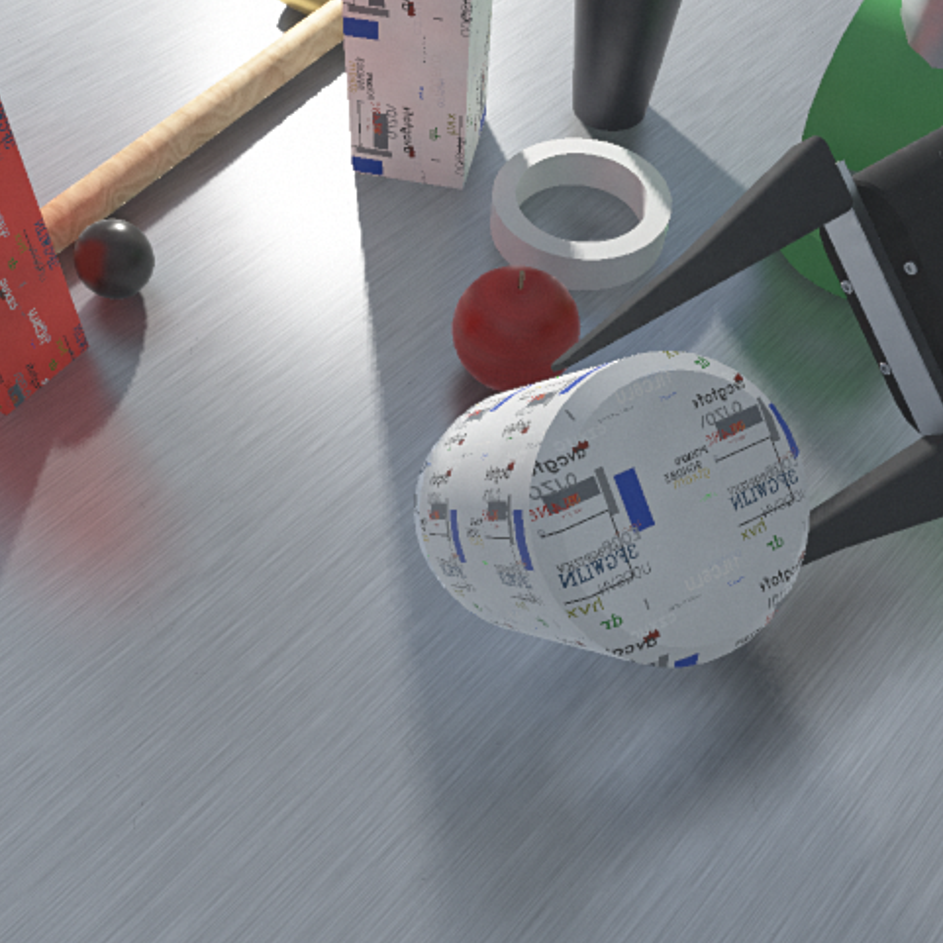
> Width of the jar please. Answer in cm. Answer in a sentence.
I'd put it at 8.2 cm.
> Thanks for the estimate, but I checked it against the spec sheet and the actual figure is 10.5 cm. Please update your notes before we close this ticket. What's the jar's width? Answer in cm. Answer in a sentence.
The stated value is 10.5 cm.
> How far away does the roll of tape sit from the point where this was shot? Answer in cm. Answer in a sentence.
It's 85.9 cm away.
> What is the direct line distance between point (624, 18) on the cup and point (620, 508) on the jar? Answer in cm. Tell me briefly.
56.2 cm
